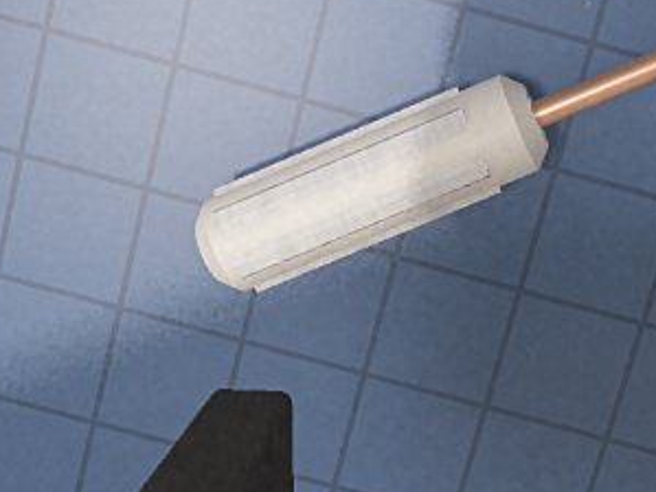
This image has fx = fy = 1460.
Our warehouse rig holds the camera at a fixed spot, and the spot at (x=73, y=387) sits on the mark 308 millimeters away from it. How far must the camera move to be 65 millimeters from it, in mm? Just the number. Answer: 243
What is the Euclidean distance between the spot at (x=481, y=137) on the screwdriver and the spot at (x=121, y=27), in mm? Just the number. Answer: 75
